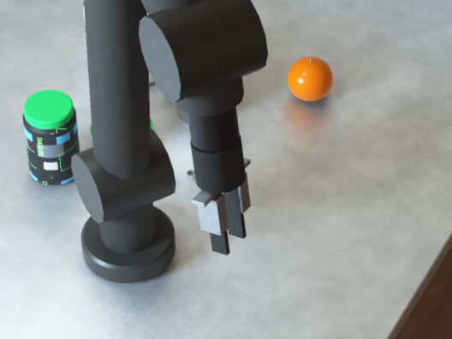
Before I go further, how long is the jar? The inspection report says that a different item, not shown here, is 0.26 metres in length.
0.14 metres
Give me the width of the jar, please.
0.07 metres
